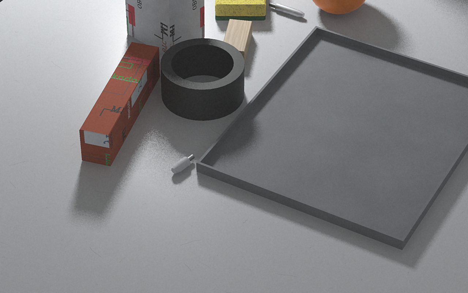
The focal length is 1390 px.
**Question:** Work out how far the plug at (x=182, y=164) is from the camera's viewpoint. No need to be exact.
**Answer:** That's 1.6 metres.

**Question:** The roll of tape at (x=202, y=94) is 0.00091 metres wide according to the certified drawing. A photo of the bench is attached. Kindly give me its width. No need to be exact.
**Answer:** That 0.00091 metres doesn't fit this picture. I'd estimate 0.1 metres.

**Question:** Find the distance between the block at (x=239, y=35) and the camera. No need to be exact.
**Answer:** I'd estimate 1.8 metres.

